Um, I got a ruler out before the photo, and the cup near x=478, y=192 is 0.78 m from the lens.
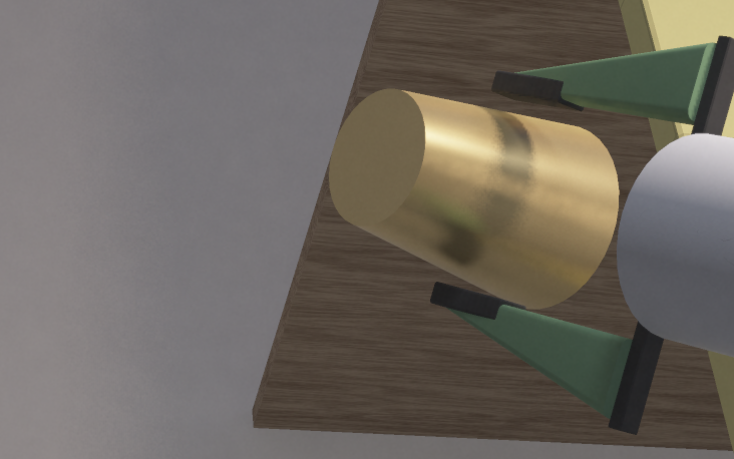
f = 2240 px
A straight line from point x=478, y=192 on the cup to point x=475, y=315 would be 0.04 m long.
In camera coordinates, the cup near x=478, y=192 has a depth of 0.78 m.
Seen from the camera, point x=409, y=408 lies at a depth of 2.04 m.
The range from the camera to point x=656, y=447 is 2.13 m.
